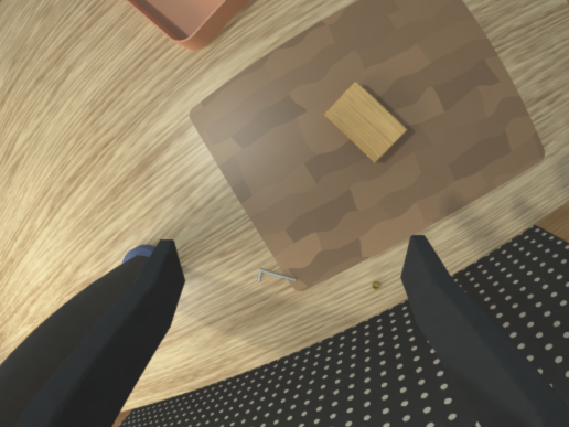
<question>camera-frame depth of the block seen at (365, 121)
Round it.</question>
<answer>0.35 m</answer>
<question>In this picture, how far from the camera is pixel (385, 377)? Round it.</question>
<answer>0.7 m</answer>
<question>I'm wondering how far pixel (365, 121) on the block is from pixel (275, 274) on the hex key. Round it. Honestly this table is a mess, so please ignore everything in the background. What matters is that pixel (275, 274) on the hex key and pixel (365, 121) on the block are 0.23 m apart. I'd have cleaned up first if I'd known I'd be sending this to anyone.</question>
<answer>0.23 m</answer>
